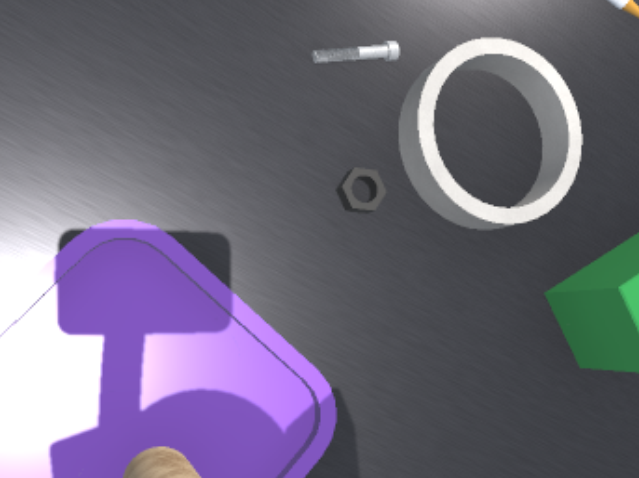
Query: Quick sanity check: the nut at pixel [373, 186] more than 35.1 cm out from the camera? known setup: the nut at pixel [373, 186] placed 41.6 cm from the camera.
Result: Yes.
